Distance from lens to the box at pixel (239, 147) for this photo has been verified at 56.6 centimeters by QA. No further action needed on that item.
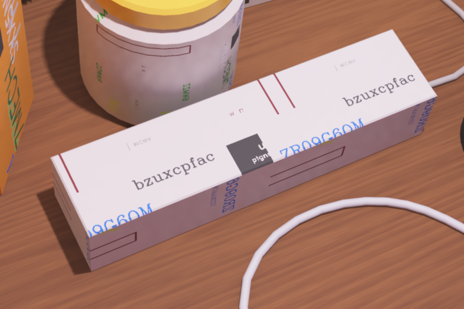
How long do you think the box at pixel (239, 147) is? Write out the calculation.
Distance from the camera = 56.6 cm (your figure)
Edge pixels: (65, 216), (419, 69)
Apparent span = √((419 - 65)² + (216 - 69)²) = 383 px
Focal length ≈ 1130 px
Actual span = distance from the camera · apparent span / focal length = 56.6 · 383 / 1130 = 19.2 cm
